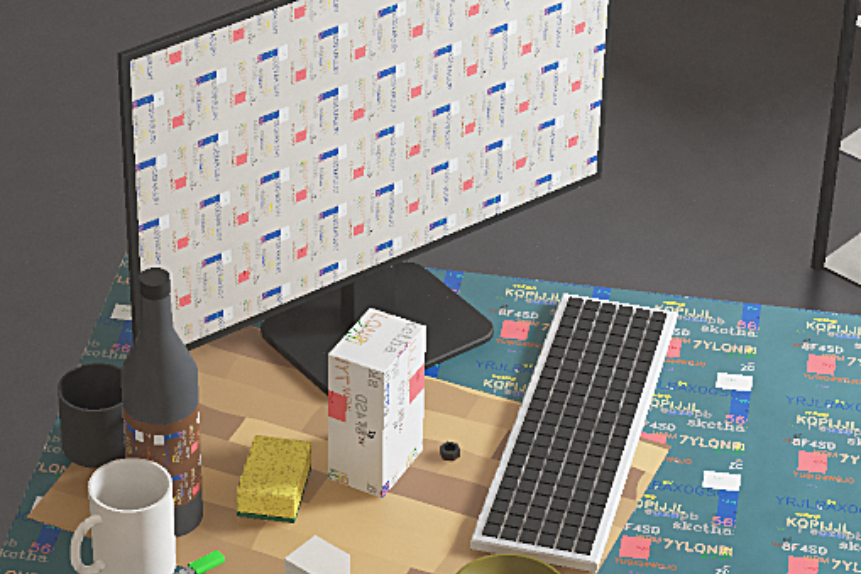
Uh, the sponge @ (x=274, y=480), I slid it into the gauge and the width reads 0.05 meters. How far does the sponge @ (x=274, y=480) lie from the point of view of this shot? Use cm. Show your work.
True span ≈ 5.0 cm (your figure)
Edge pixels: (242, 475), (304, 482)
Span in pixels = √((304 - 242)² + (482 - 475)²) = 62 px
Focal length ≈ 2870 px
Depth = focal length × true span / span in pixels = 2870 × 5.0 / 62 = 231.5 cm
